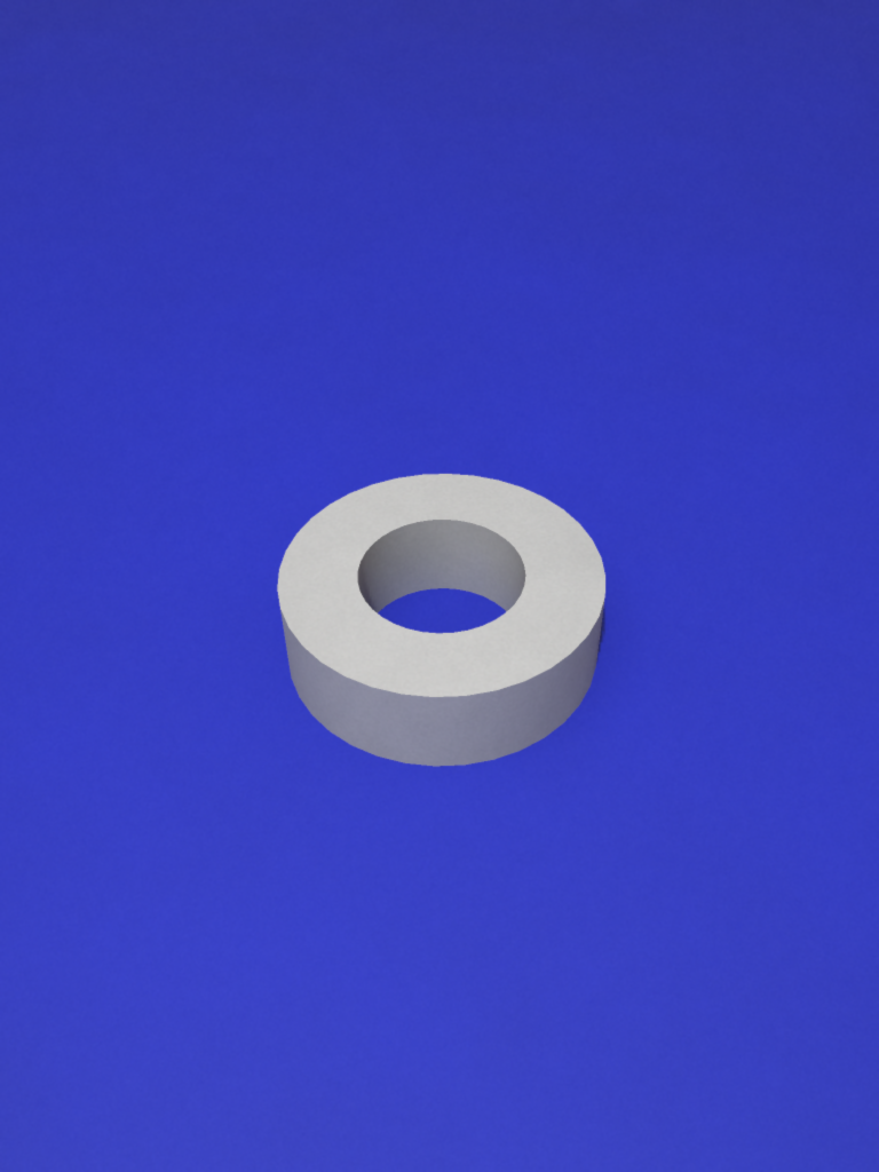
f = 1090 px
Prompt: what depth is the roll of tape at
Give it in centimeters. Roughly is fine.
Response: Around 19 cm

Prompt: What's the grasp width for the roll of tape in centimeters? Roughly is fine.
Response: Around 6 cm

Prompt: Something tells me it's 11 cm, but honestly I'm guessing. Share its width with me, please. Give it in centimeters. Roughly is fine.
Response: Around 6 cm

